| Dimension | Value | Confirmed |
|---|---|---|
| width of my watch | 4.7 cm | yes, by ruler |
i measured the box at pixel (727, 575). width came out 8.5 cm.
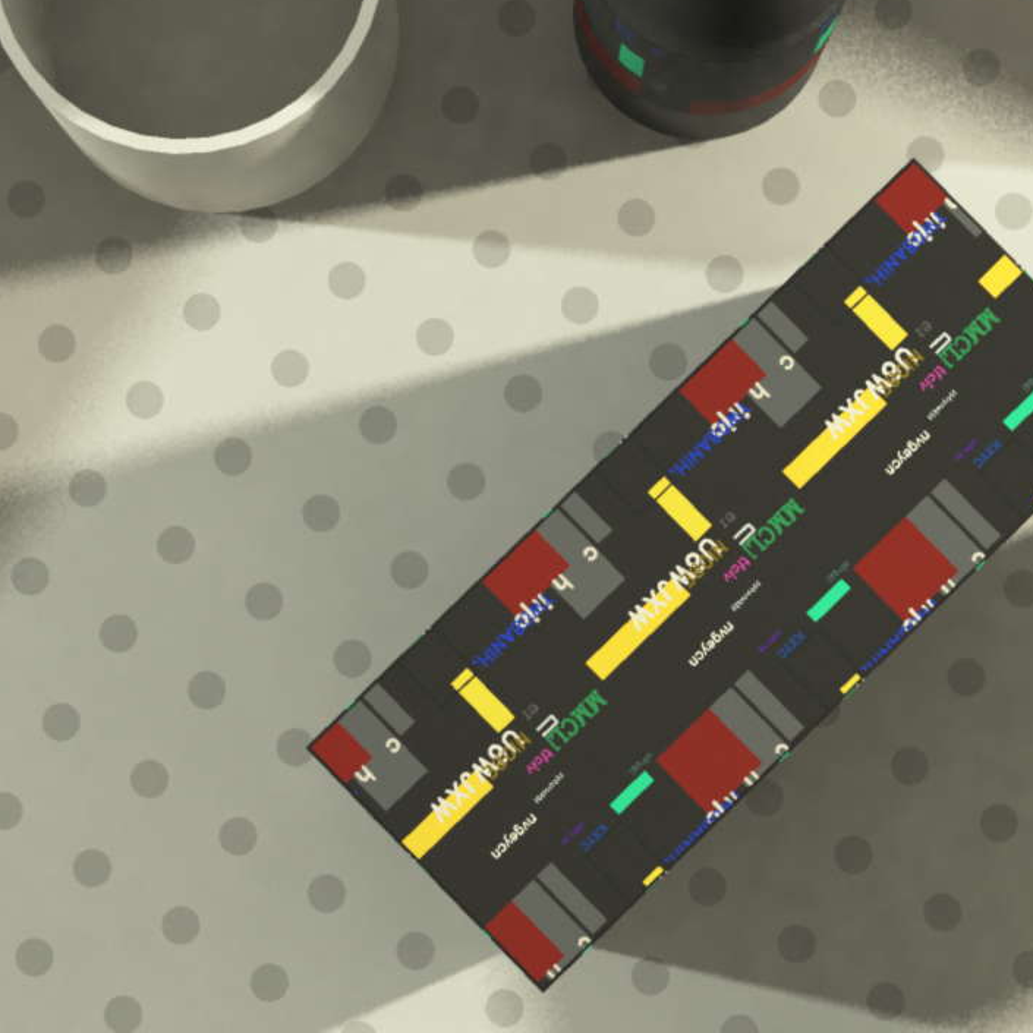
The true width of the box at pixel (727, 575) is 8.5 cm.
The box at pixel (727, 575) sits 103.1 cm from the camera.
